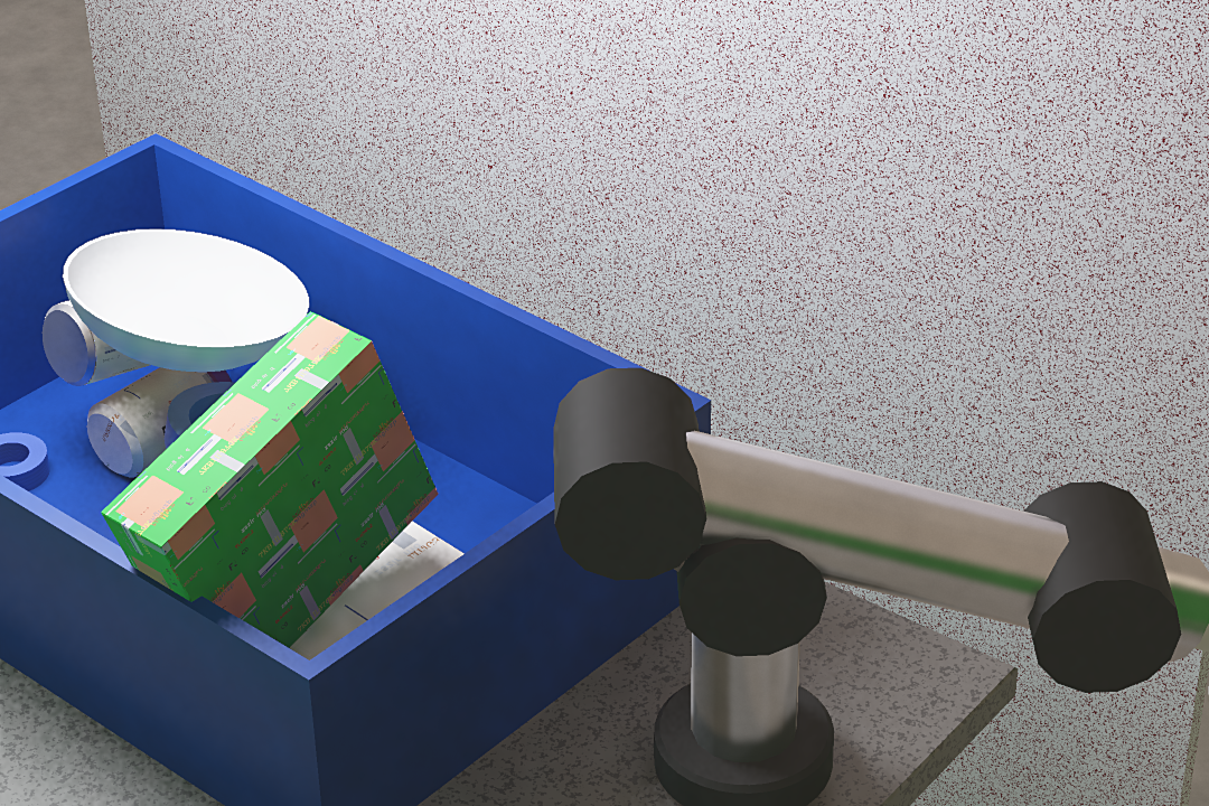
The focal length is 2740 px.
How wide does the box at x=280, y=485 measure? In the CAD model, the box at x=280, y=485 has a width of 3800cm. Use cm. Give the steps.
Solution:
3800cm can't be right, so I'll go by the picture.
Depth ≈ 182.6 cm
Endpoints: (179, 595), (392, 390)
Size in pixels = √((392 − 179)² + (595 − 390)²) = 296 px
Real size = depth × size in pixels ÷ focal length = 182.6 × 296 ÷ 2740 = 19.7 cm
